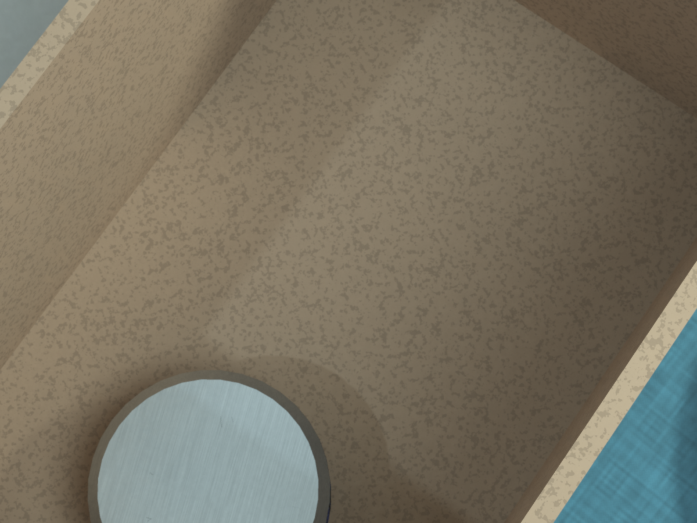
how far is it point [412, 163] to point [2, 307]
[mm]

~167mm

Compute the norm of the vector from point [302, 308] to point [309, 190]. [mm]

~46mm

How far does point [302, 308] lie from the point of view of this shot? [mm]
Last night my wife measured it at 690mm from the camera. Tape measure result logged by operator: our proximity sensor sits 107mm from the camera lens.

690mm

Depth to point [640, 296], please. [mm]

~691mm

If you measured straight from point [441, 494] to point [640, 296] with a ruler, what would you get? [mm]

~108mm

